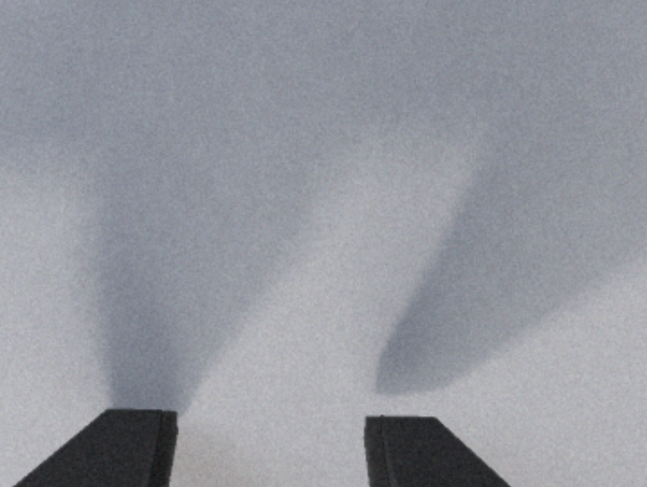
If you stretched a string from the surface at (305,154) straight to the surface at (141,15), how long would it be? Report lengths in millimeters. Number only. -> 30
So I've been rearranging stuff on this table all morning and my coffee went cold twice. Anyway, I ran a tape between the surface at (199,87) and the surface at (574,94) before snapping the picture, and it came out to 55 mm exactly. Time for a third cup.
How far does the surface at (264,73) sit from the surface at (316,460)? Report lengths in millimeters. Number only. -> 57
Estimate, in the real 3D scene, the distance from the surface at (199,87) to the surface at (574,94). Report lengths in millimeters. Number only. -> 55
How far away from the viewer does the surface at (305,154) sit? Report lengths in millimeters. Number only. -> 118
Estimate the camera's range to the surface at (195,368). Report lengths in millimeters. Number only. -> 119
